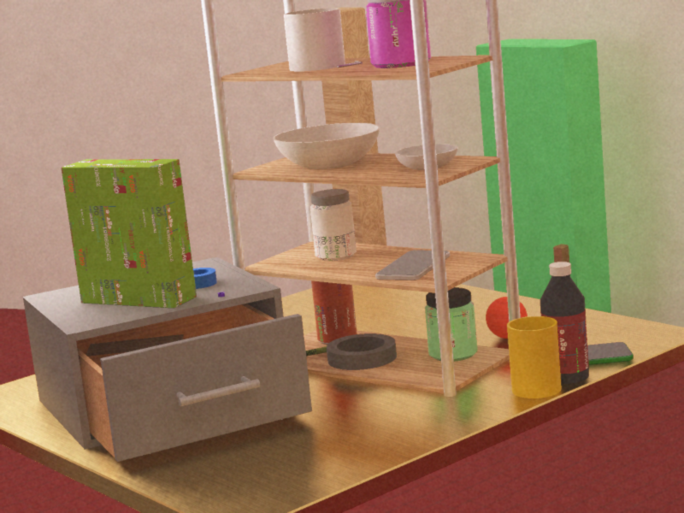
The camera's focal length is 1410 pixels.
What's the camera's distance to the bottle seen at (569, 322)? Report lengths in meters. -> approximately 2 m
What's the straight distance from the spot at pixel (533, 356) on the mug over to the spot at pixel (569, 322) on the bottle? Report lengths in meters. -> approximately 0.08 m
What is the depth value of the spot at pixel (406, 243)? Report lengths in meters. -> approximately 4.69 m
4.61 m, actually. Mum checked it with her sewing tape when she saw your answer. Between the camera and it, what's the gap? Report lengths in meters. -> 4.61 m
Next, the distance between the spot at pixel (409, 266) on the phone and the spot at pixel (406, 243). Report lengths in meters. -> approximately 2.55 m
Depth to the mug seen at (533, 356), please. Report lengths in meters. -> approximately 1.93 m
